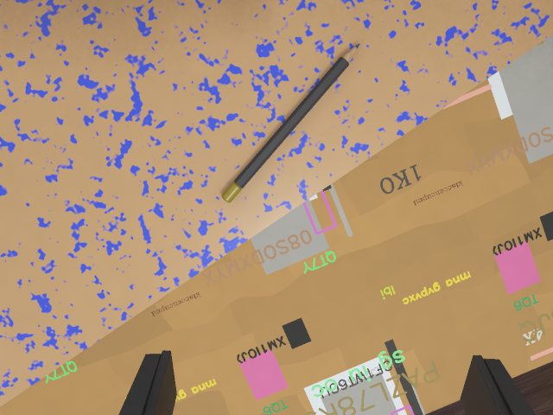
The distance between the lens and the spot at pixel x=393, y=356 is 15 inches.
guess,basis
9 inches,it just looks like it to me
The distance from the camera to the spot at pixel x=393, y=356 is 15 inches.
